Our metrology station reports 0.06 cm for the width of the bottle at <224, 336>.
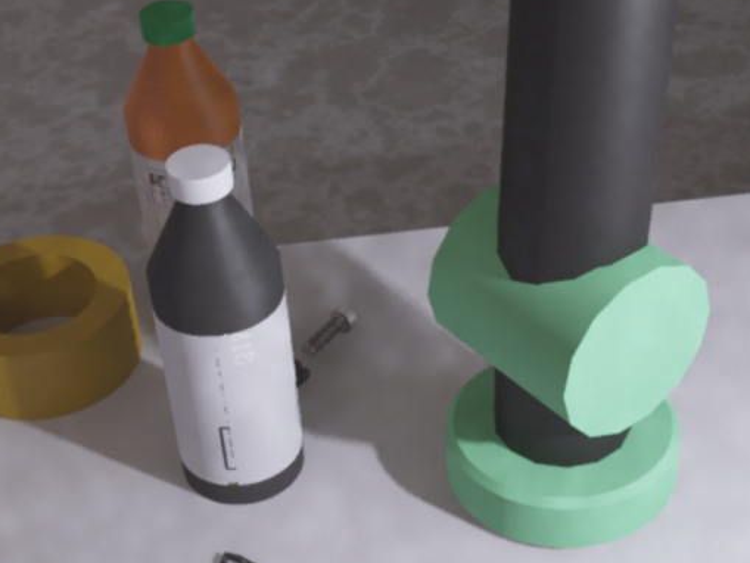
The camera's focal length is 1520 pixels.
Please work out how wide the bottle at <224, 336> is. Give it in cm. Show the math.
0.06 cm can't be right, so I'll go by the picture.
Distance ≈ 74.1 cm
Edge pixels: (159, 336), (286, 313)
Size in pixels = sqrt((286 - 159)^2 + (336 - 313)^2) = 129 px
Real size = distance * size in pixels / focal length = 74.1 * 129 / 1520 = 6.3 cm
